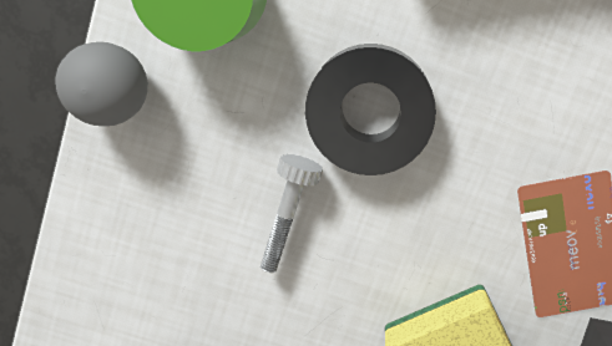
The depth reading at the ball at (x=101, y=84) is 321 mm.
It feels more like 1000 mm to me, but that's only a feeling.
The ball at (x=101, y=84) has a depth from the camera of 321 mm.
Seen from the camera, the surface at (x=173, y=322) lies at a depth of 404 mm.
